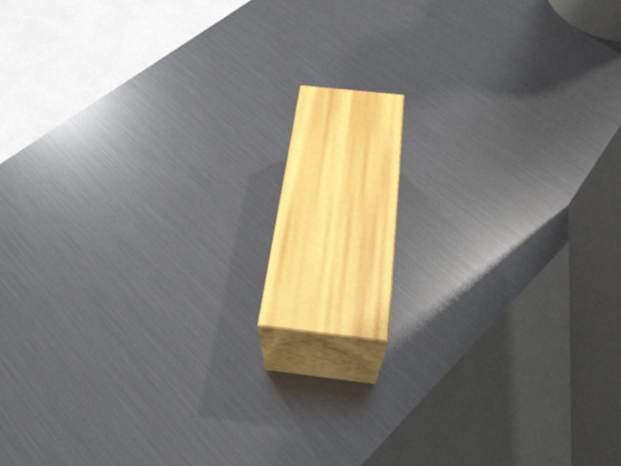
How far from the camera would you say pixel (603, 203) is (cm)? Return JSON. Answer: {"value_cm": 19.3}
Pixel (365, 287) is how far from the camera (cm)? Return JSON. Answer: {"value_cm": 17.1}
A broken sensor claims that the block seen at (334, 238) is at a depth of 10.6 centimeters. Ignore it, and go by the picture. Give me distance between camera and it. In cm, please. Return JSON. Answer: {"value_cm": 17.9}
